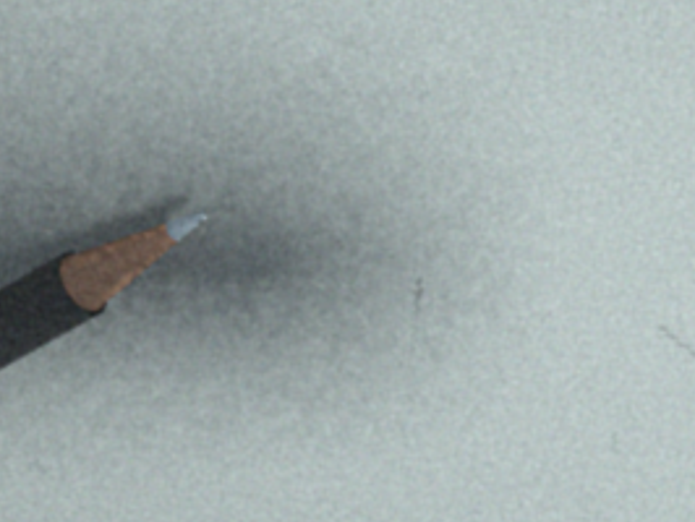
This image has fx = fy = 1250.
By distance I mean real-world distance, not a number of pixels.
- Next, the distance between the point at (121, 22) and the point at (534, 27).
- 2.1 inches
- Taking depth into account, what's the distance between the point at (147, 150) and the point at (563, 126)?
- 2.2 inches
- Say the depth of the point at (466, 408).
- 7.4 inches
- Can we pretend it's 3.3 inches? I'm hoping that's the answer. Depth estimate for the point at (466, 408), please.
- 7.4 inches
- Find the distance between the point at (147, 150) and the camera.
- 6.7 inches
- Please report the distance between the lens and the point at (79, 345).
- 7.4 inches
